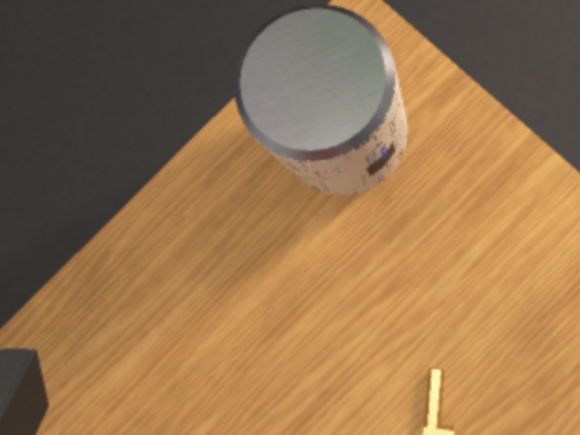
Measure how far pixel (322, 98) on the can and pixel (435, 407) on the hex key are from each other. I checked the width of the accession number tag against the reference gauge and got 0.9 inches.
7.1 inches
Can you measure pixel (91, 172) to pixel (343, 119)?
8.1 inches
